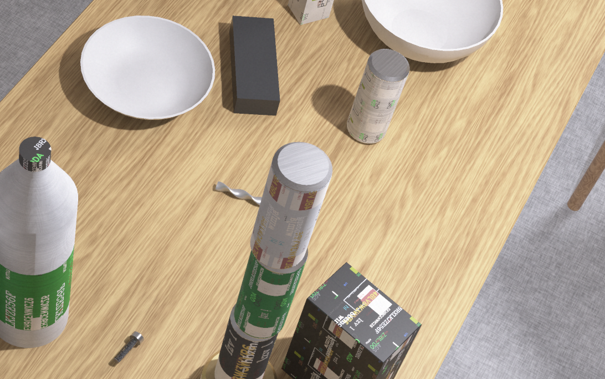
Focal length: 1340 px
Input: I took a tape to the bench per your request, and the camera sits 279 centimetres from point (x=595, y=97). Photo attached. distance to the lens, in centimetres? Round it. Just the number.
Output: 279
